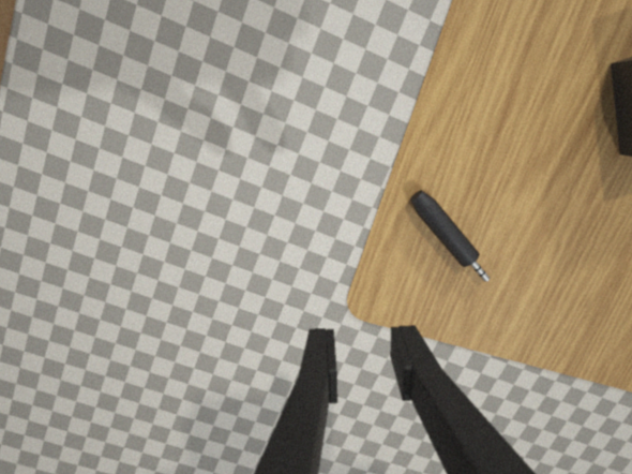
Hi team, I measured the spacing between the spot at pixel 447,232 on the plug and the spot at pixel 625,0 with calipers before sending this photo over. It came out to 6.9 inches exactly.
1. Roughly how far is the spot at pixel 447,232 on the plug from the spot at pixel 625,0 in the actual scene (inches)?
It's 6.9 inches.
